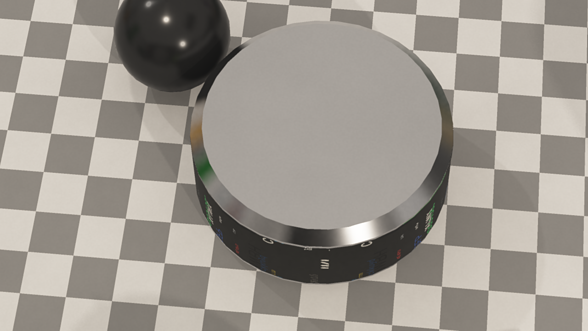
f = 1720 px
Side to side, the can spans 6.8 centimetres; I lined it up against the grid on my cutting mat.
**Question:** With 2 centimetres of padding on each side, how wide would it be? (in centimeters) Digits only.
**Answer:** 10.8

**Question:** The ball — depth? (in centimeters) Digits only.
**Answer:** 46.2

